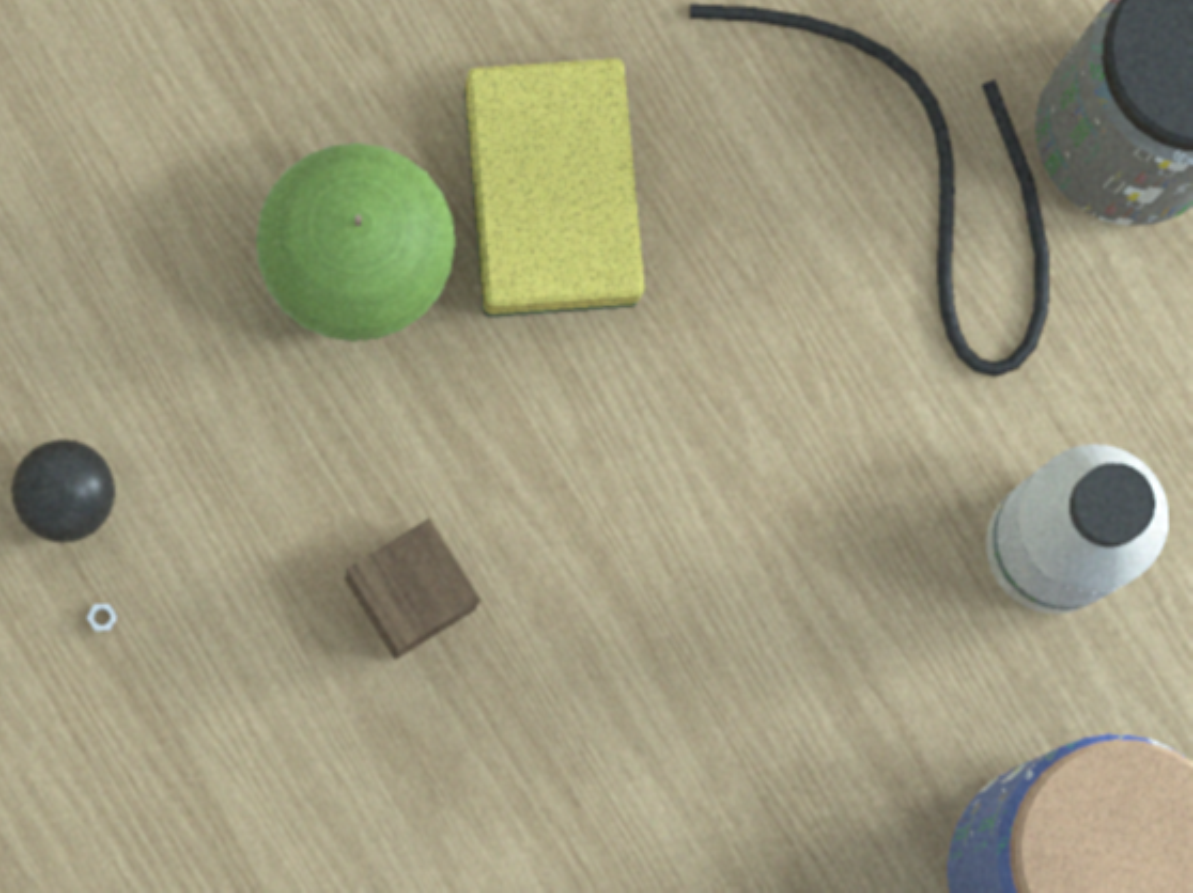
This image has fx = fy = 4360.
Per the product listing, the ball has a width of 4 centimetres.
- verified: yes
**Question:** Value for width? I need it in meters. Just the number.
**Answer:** 0.04

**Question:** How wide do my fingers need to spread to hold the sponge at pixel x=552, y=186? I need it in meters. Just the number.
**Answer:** 0.07

